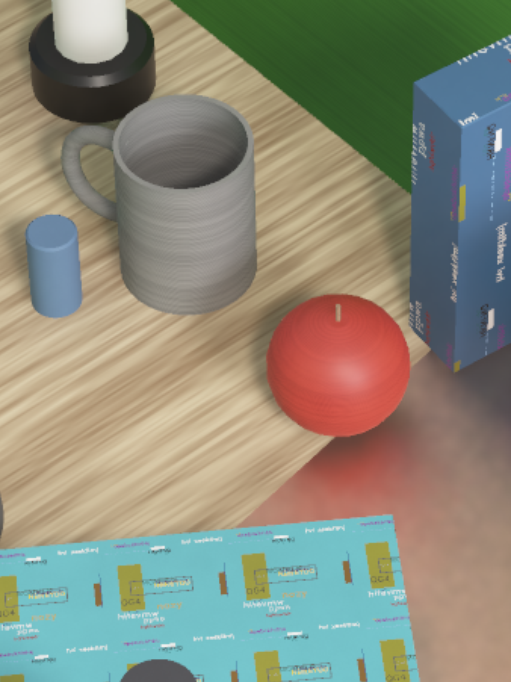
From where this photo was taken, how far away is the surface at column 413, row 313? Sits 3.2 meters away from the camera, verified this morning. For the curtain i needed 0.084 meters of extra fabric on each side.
3.2 meters
